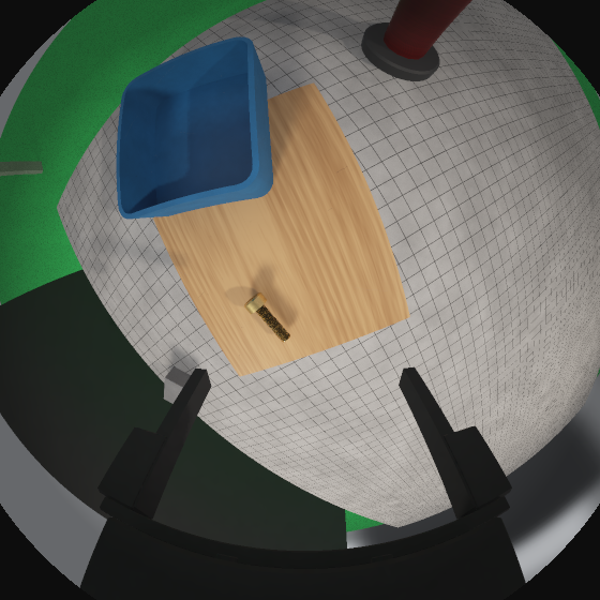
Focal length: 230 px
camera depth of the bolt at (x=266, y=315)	0.226 m
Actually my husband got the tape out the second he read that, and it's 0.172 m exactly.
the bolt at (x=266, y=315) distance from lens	0.172 m
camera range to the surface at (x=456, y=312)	0.176 m
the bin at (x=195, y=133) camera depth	0.132 m
